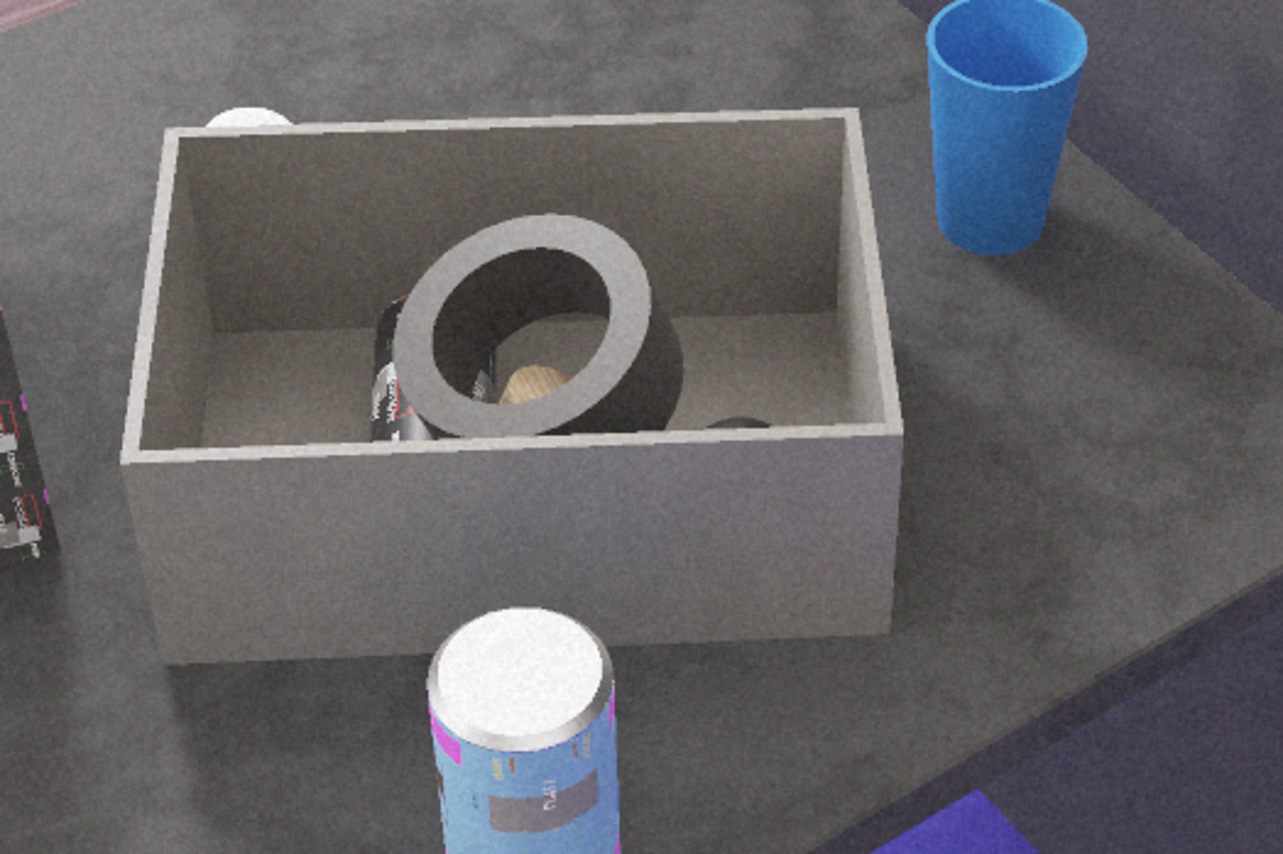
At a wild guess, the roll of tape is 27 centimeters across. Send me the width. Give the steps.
Distance from the camera ≈ 112.7 cm
Opposite edges: (394, 331), (670, 321)
Span in pixels = √((670 - 394)² + (331 - 321)²) = 276 px
Focal length ≈ 2790 px
Real span = distance from the camera × span in pixels / focal length = 112.7 × 276 / 2790 = 11.1 cm
